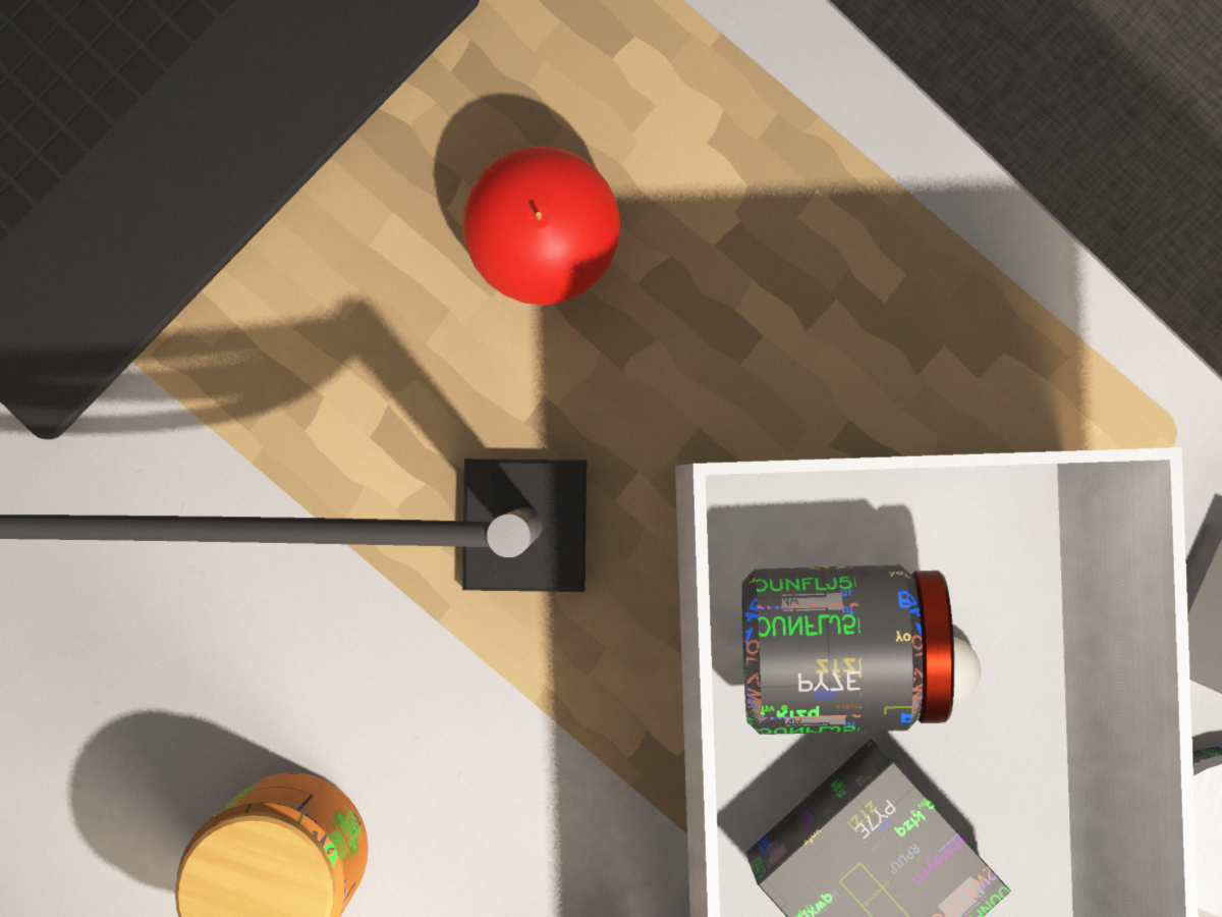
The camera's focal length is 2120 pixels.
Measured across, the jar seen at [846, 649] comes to 97 mm.
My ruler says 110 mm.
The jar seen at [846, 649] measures 110 mm across.
